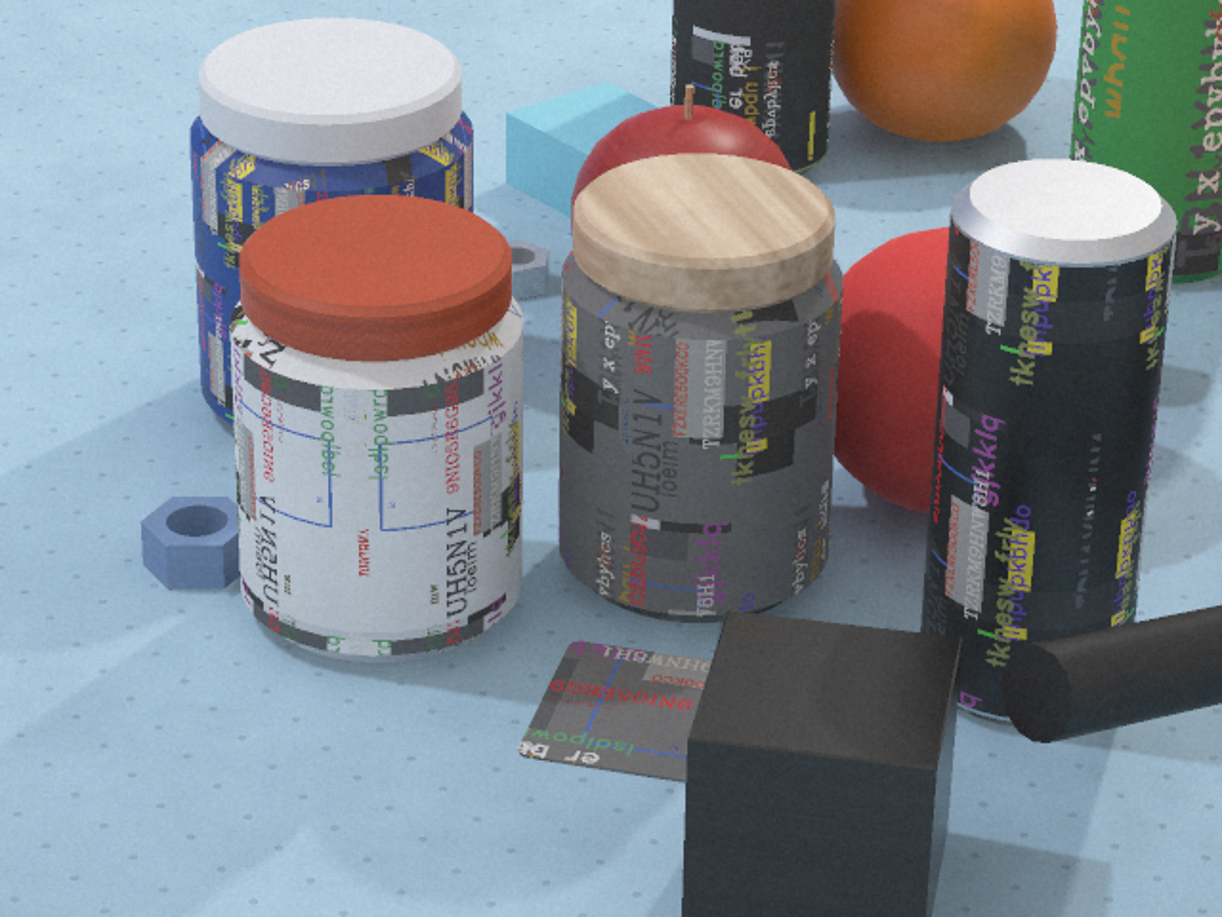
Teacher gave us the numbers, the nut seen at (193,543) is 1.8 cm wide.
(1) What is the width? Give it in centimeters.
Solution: 1.8 cm.
